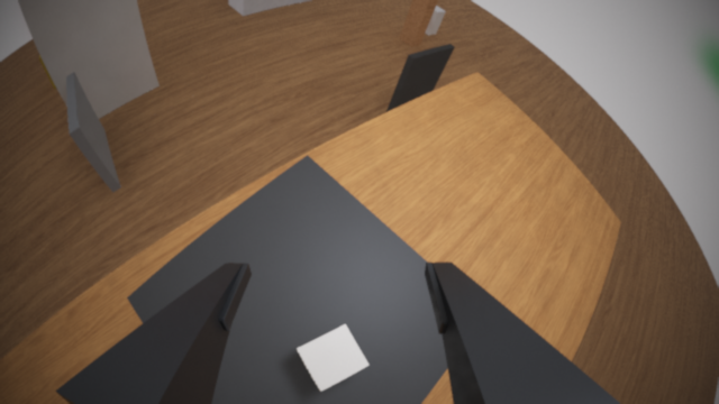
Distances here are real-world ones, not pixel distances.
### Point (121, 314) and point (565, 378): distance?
0.438 m

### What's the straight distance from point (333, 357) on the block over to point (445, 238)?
0.249 m

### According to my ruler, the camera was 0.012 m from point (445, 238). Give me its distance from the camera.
I think there's been a mix-up: it looks like 0.442 m, not 0.012 m.

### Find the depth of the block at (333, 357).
0.281 m

